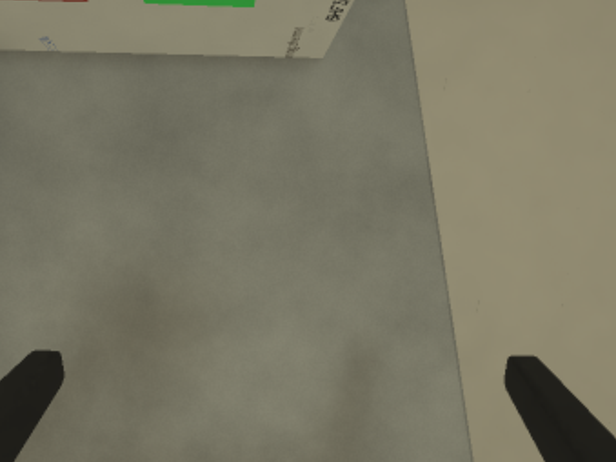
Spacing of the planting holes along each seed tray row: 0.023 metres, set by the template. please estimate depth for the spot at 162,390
Somewhere near 0.227 metres.
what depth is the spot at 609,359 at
Roughly 0.97 metres from the viewpoint.
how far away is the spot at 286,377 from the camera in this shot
0.235 metres from the camera.
